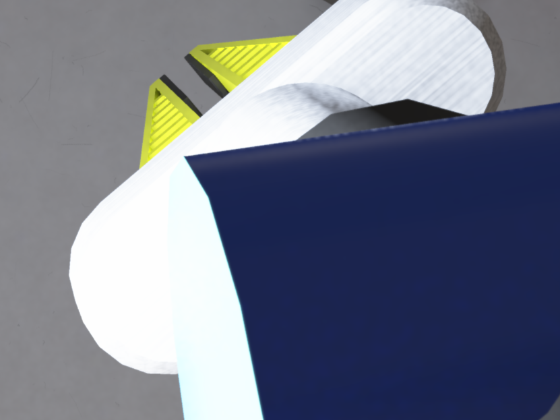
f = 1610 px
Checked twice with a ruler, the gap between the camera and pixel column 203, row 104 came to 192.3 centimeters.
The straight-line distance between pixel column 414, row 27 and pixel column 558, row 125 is 15.1 centimeters.
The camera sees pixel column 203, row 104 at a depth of 192.3 centimeters.
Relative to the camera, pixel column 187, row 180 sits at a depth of 22.9 centimeters.
